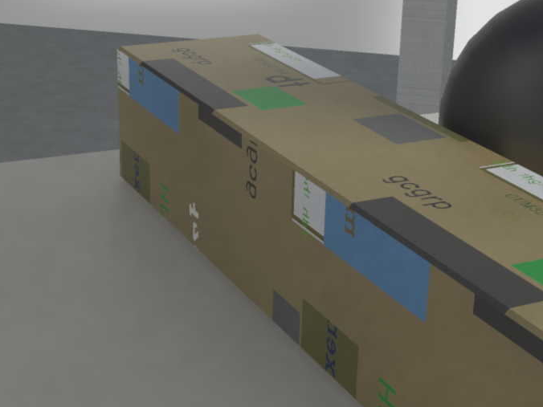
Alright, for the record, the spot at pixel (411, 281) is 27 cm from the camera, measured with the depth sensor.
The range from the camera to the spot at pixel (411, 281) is 27 cm.
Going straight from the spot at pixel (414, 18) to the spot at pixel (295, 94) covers 455 cm.
